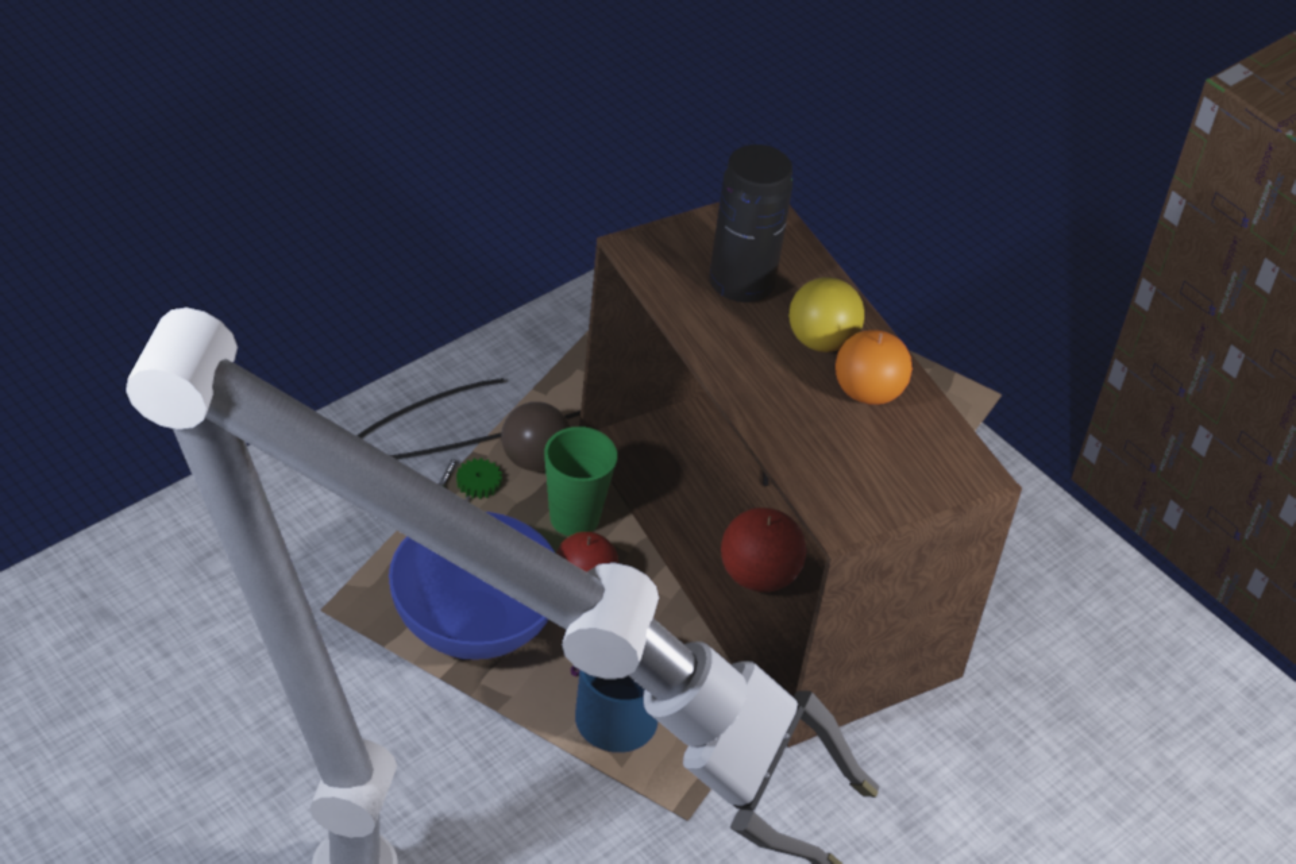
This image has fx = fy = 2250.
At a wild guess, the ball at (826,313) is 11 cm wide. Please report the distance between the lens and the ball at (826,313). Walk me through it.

Physical size ≈ 6.4 cm
Endpoints: (800, 339), (851, 288)
Size in pixels = √((851 - 800)² + (339 - 288)²) = 72 px
Depth = focal length × physical size / size in pixels = 2250 × 6.4 / 72 = 200.0 cm
